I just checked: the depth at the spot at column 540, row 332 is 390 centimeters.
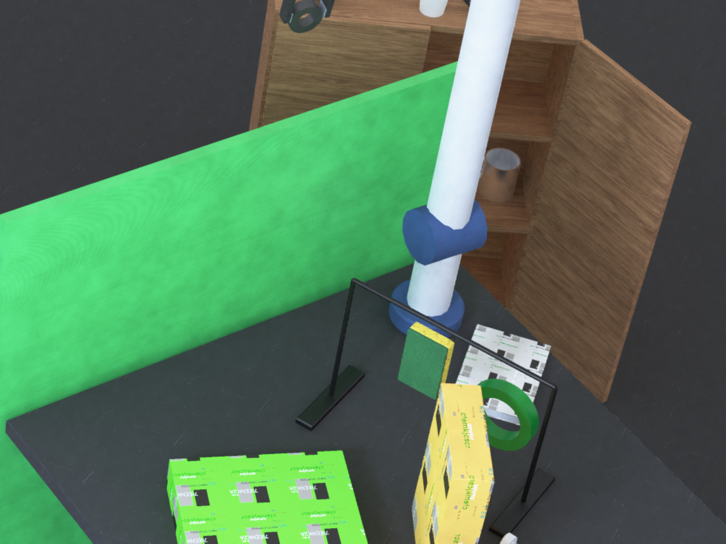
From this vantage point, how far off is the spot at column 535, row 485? It's 285 centimeters away.
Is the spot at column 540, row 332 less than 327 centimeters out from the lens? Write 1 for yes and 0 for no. 0
